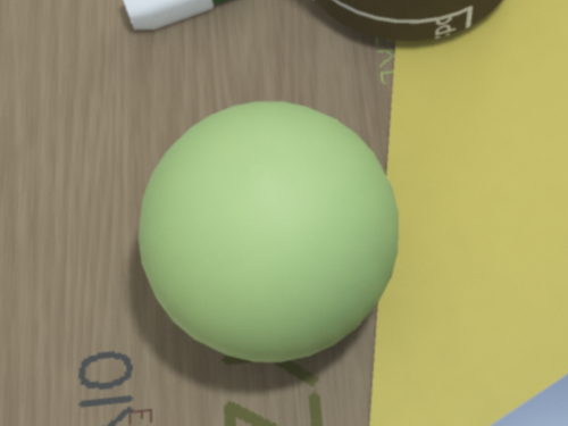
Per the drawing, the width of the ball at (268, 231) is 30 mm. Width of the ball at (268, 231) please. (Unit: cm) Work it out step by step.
Actual size ≈ 3.0 cm (from the question)
Answer: 3.0 cm
